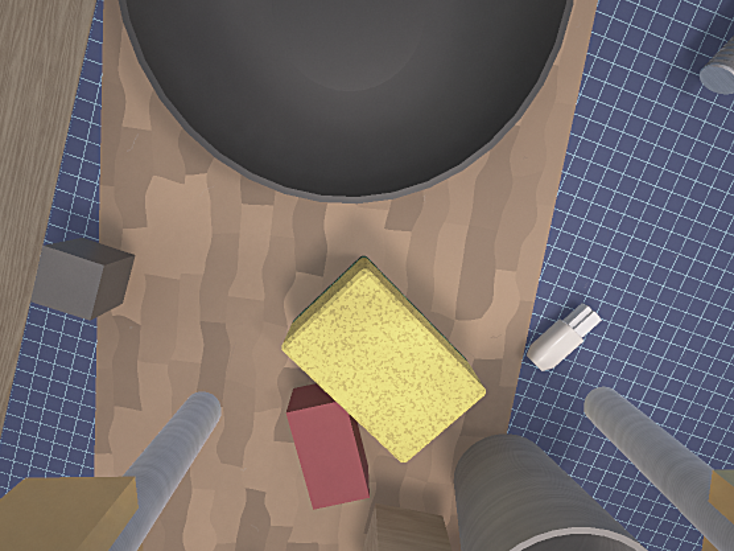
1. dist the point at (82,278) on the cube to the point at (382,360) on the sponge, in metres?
0.152
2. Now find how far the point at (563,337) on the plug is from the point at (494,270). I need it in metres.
0.052
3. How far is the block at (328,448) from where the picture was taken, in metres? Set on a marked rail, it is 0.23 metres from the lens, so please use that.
0.23
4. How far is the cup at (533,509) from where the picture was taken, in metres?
0.191
